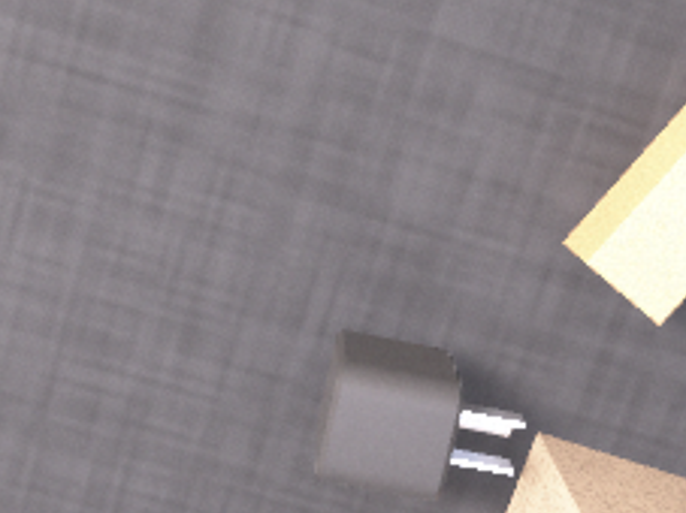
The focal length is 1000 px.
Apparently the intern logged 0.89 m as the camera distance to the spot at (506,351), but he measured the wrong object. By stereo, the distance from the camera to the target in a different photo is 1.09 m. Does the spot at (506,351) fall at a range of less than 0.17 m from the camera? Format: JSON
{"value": false}
